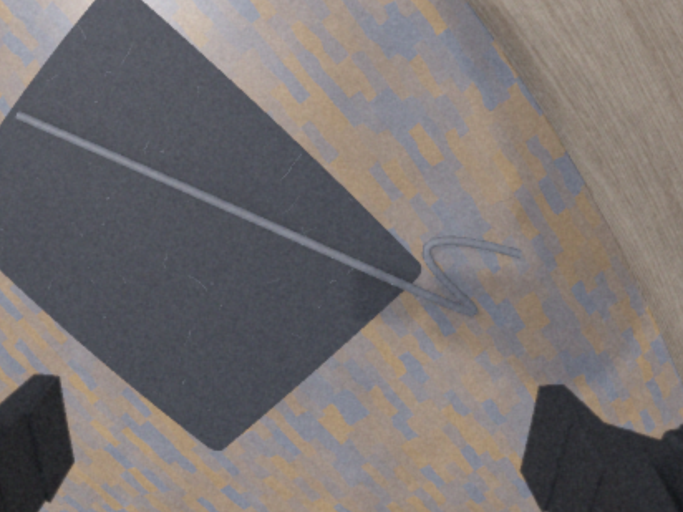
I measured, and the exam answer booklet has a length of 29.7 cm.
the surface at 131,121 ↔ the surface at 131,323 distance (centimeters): 14.7
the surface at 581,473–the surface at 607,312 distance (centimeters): 36.4
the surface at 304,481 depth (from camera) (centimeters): 45.3
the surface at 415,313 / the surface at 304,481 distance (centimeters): 17.1
